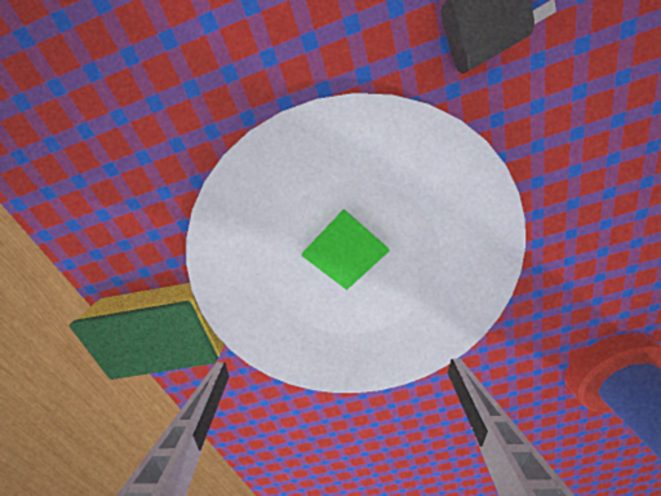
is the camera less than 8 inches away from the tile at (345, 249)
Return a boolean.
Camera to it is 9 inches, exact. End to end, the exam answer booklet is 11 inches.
False.

